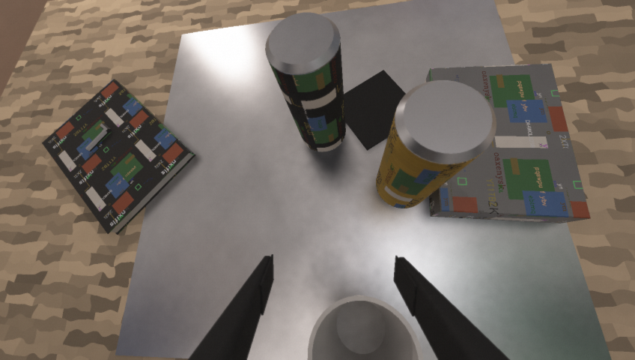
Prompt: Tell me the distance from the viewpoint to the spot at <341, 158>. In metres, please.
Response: 0.276 metres

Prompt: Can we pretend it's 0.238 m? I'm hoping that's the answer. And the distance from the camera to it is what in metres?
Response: 0.276 metres

